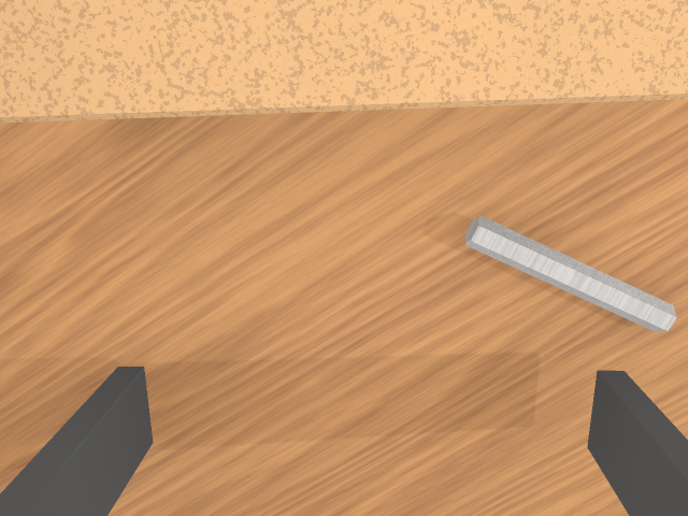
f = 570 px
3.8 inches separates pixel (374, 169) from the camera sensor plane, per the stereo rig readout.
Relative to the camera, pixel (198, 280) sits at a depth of 4 inches.
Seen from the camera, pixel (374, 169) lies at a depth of 3.8 inches.
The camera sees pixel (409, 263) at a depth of 4 inches.
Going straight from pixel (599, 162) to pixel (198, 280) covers 2.9 inches.
